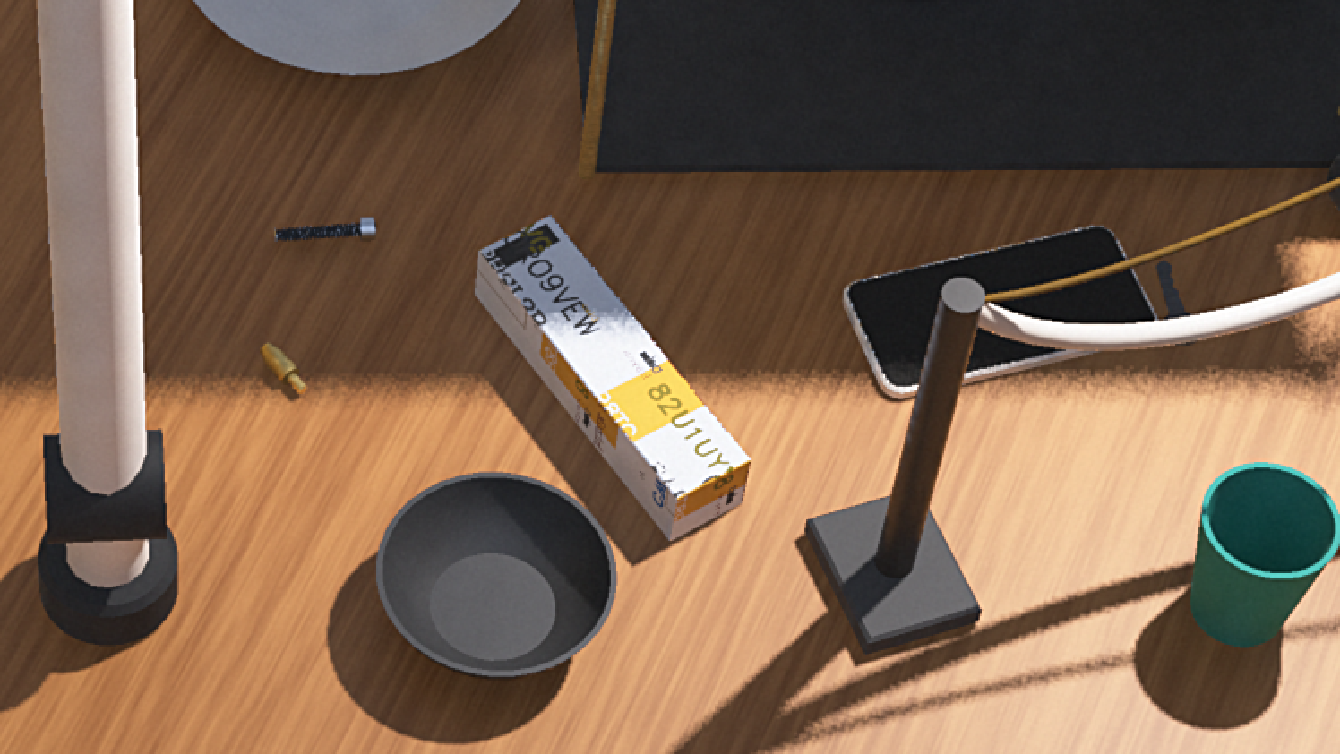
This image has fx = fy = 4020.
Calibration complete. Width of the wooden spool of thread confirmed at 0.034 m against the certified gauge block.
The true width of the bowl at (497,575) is 0.12 m.
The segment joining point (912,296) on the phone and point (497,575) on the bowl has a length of 0.28 m.
